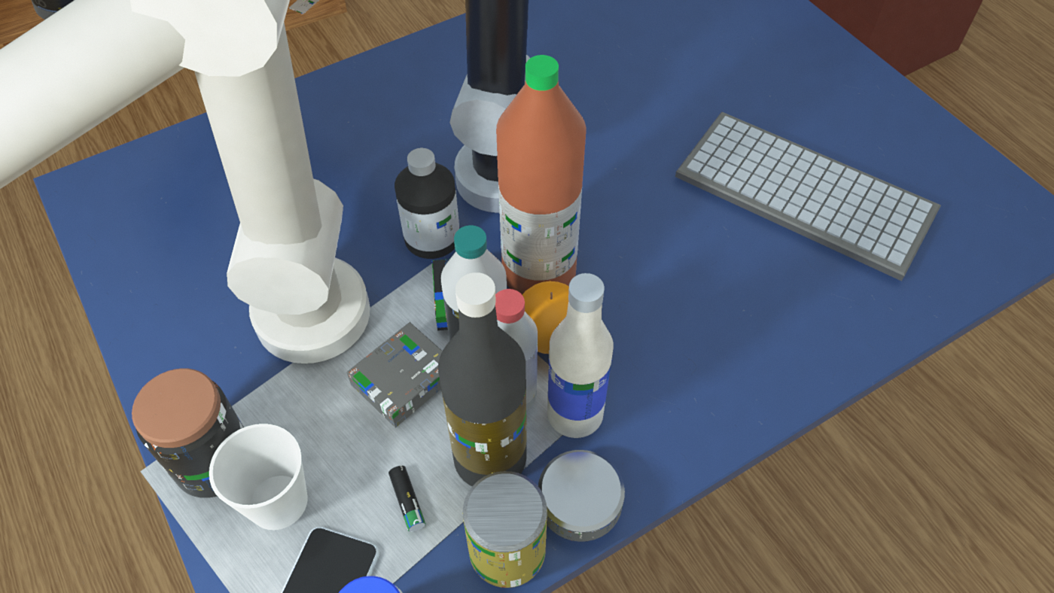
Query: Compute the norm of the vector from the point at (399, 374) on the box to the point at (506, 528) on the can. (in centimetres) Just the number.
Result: 24.3
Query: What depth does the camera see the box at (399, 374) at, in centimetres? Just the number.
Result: 94
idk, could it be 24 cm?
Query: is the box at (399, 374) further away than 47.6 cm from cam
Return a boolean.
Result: True
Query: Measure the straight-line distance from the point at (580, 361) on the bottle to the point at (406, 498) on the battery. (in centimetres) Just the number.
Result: 22.7
